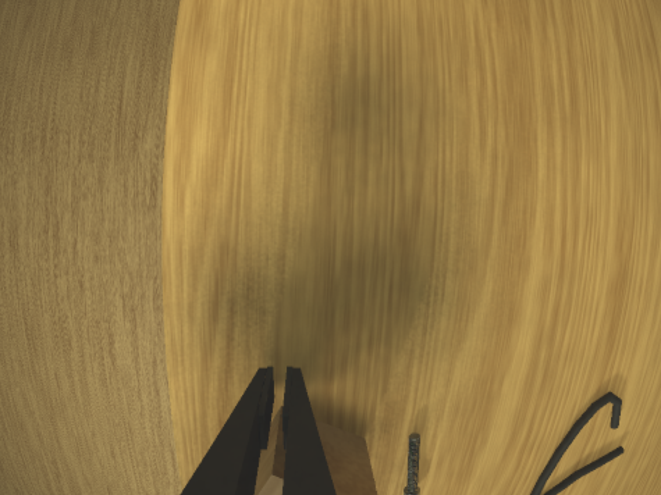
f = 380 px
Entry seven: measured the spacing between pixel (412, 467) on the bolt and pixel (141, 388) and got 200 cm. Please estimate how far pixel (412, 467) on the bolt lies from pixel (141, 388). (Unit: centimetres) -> Based on your figure, 200 cm.
